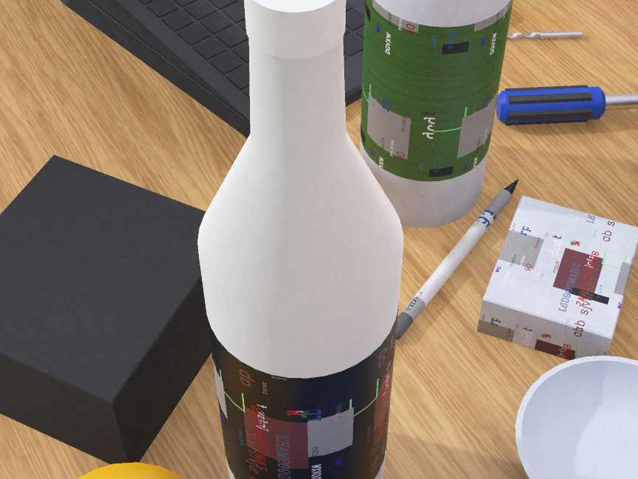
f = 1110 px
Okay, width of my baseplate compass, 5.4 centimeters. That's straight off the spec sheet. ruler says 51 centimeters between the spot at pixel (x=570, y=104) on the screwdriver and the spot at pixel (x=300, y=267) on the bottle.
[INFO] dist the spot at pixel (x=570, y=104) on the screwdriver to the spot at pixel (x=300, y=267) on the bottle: 51 centimeters
